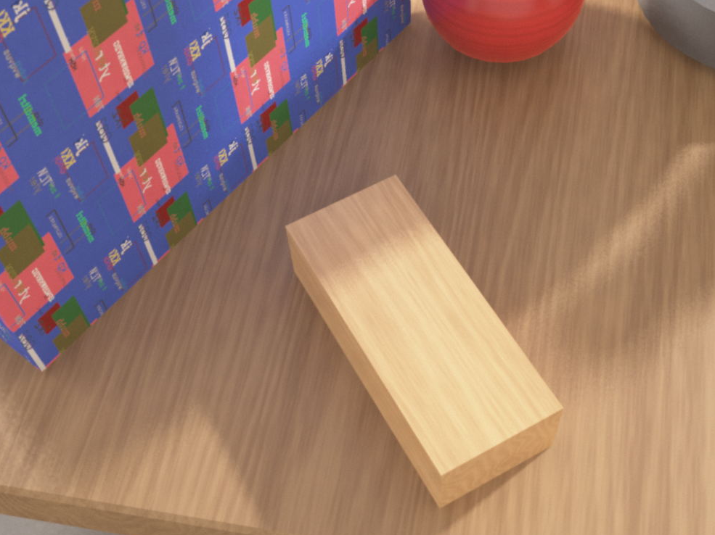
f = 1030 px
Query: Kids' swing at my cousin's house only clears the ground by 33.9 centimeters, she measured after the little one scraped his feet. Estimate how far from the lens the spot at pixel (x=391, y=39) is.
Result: 43.3 centimeters.
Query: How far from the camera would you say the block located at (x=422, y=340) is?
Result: 32.4 centimeters.
